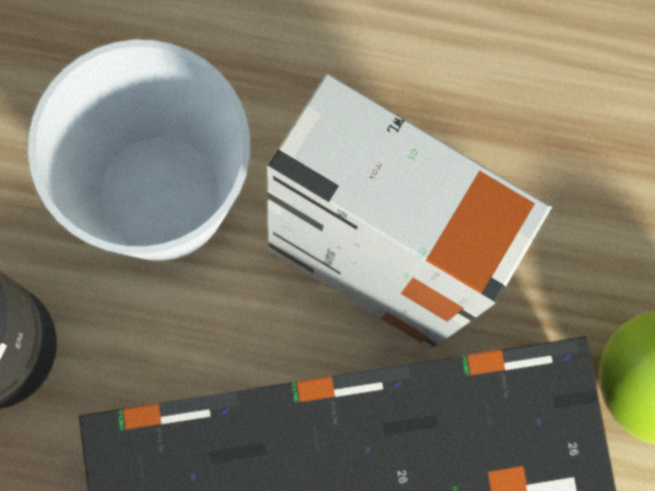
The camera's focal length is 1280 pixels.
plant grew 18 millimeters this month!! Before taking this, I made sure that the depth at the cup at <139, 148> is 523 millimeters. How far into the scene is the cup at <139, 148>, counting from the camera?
523 millimeters
